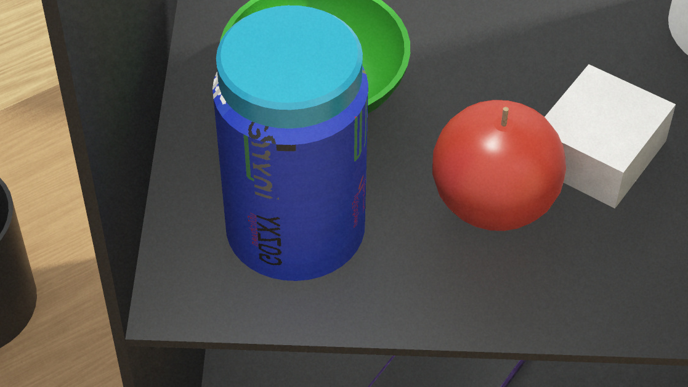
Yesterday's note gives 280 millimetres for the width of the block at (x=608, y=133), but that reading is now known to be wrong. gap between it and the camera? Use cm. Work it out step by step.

True size ≈ 5.3 cm
Endpoints: (551, 109), (651, 159)
Apparent size = sqrt((651 - 551)^2 + (159 - 109)^2) = 112 px
Focal length ≈ 1430 px
Distance from the camera = focal length * true size / apparent size = 1430 * 5.3 / 112 = 67.7 cm
